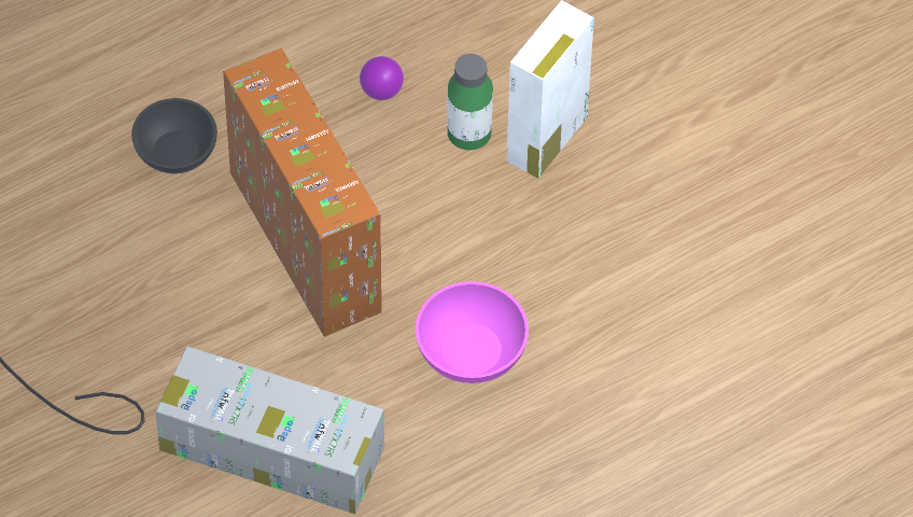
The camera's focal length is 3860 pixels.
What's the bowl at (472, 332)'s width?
0.3 feet

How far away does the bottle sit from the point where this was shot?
11.8 feet

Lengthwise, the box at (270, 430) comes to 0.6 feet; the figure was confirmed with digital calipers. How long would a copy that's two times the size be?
1.2 feet

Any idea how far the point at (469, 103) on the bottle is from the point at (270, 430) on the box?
1.2 feet

